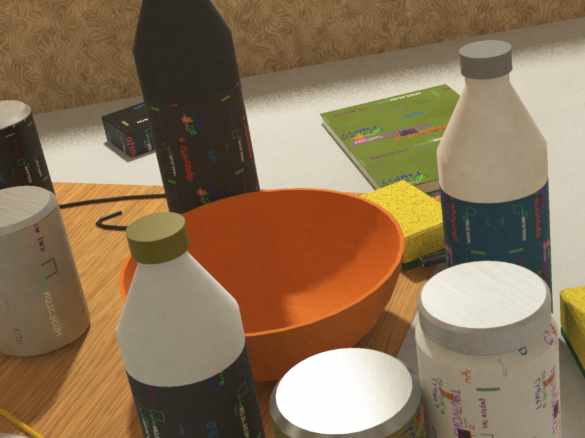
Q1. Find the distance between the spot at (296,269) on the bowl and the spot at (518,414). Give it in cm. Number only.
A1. 33.1

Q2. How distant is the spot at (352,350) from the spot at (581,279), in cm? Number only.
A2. 28.8

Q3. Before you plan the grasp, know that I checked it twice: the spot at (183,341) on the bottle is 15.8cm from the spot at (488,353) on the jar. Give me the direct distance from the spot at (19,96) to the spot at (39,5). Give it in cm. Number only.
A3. 12

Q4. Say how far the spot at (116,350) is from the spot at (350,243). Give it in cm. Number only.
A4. 20

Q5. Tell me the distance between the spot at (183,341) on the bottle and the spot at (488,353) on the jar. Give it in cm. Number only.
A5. 15.8

